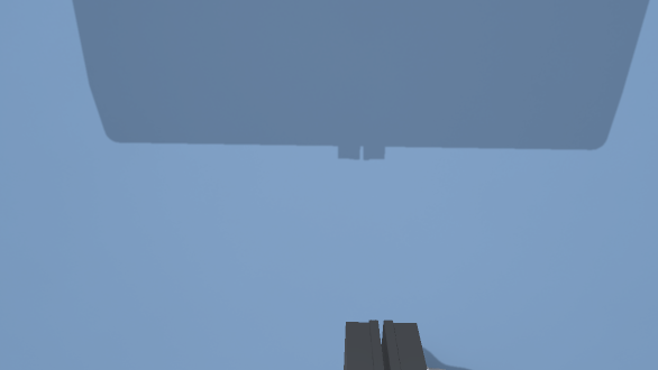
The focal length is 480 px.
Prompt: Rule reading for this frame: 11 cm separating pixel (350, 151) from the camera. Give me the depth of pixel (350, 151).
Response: 11 cm

